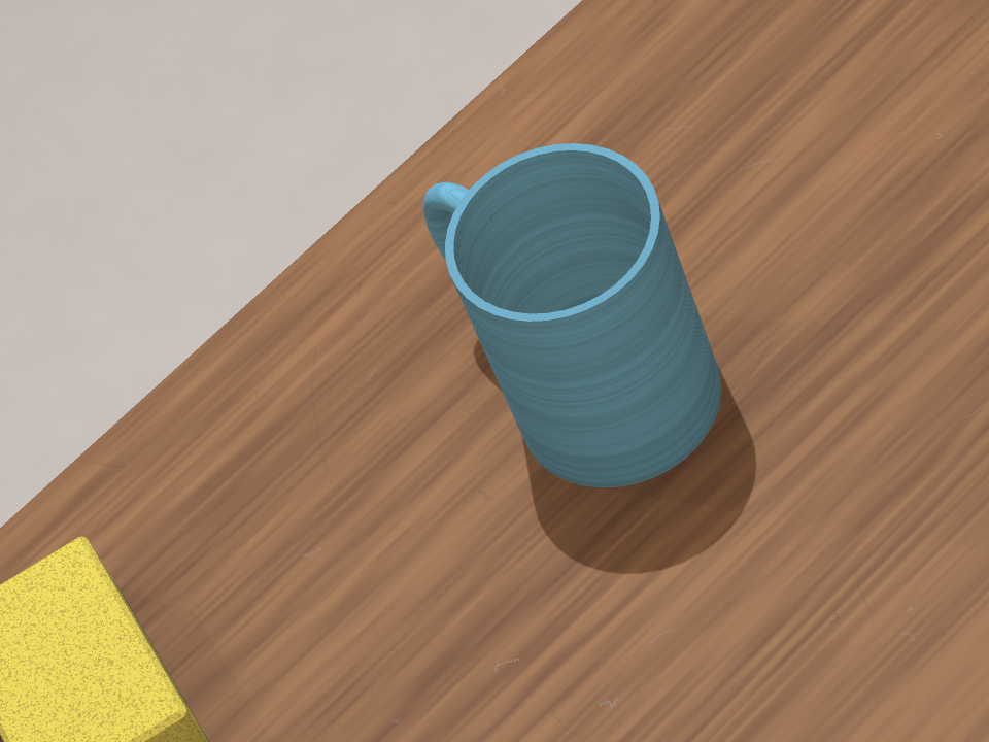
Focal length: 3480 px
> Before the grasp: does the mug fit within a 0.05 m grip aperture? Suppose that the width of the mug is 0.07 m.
nope
